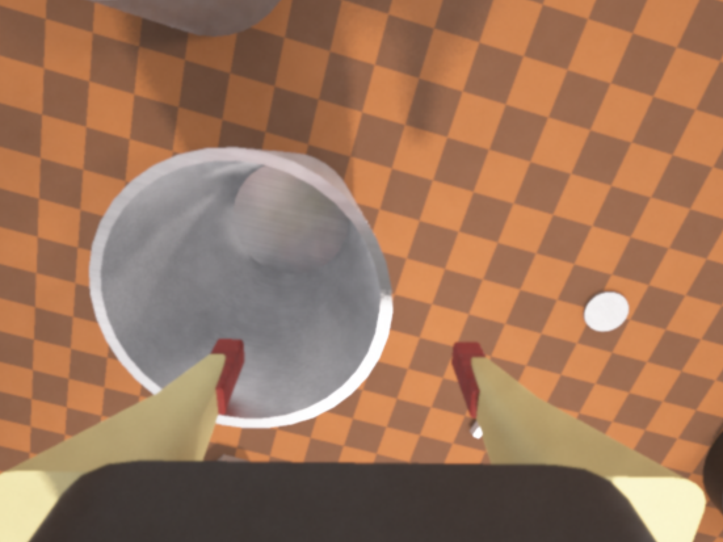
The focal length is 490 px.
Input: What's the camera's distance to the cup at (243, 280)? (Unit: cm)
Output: 20.8
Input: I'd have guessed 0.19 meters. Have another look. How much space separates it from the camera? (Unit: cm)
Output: 20.8
